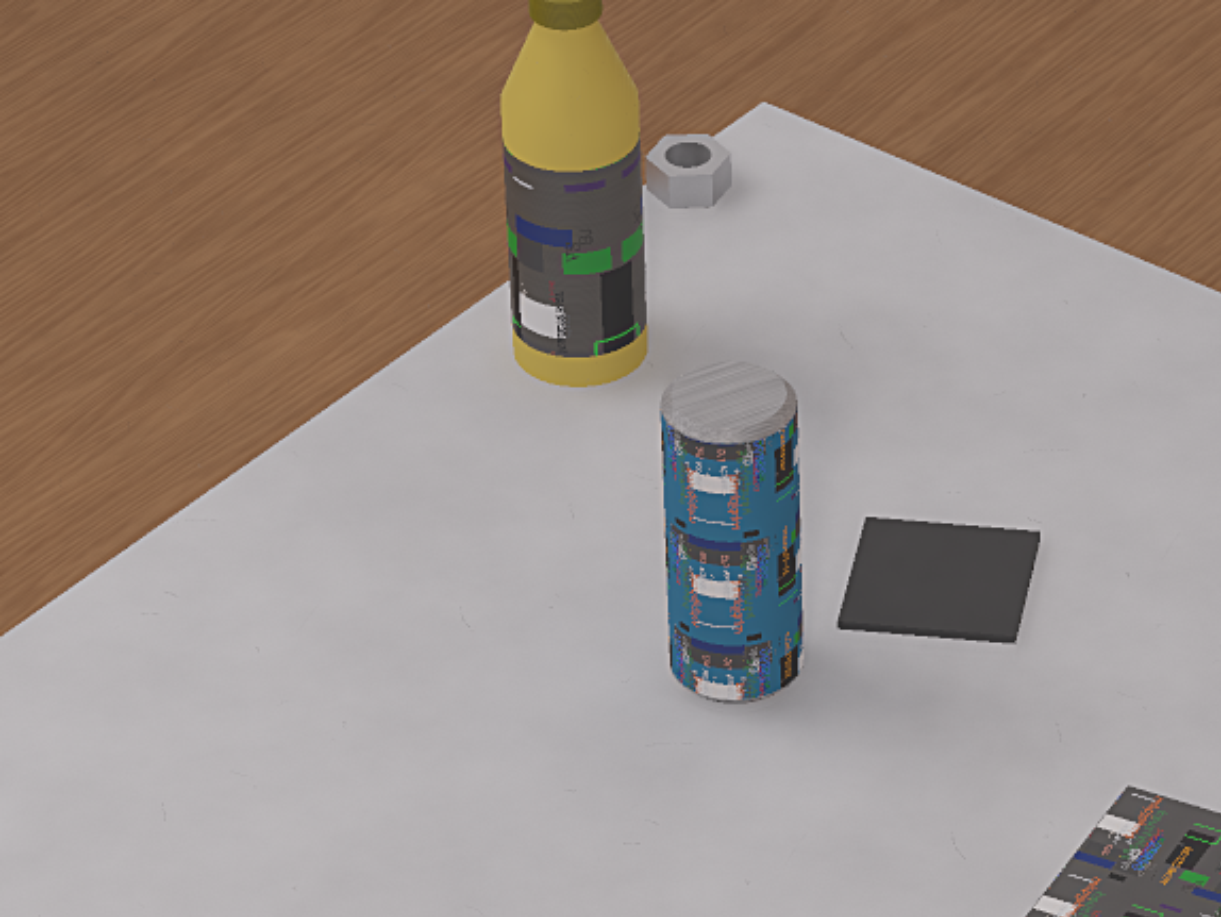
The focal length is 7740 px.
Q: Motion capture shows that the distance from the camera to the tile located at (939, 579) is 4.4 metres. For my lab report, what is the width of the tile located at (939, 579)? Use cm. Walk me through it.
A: Depth = 440.0 cm (given)
Opposite edges: (851, 572), (1029, 587)
Size in the image = sqrt((1029 - 851)**2 + (587 - 572)**2) = 179 px
True size = depth * size in the image / focal length = 440.0 * 179 / 7740 = 10.2 cm
